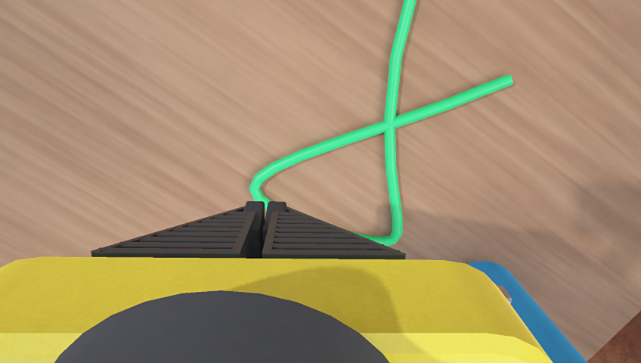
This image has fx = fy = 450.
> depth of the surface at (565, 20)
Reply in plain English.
Maybe 21.5cm.
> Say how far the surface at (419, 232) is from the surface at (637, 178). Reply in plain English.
12.1cm or so.
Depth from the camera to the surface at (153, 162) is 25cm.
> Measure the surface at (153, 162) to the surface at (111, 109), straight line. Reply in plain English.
Straight line: 3.5cm.
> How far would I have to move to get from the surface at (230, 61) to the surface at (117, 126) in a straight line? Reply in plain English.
7.1cm
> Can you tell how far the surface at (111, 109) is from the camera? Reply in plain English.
That's 23.9cm.
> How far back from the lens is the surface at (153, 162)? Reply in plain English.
25cm, as you mentioned.
